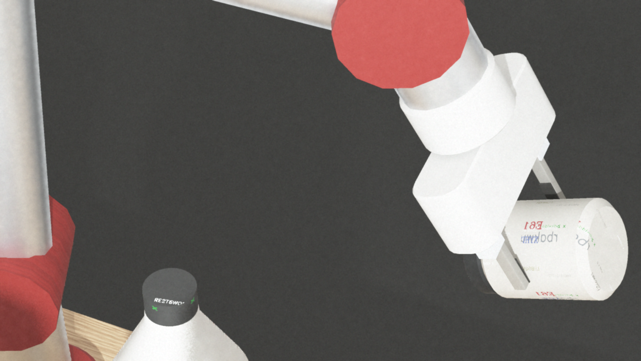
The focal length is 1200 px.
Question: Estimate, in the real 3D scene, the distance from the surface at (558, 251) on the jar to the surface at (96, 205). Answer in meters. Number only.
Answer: 1.393

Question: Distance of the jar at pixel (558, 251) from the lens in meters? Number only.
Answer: 0.825

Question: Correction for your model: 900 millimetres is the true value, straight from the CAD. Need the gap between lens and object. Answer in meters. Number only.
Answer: 0.9

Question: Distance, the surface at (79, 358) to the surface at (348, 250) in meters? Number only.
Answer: 1.164

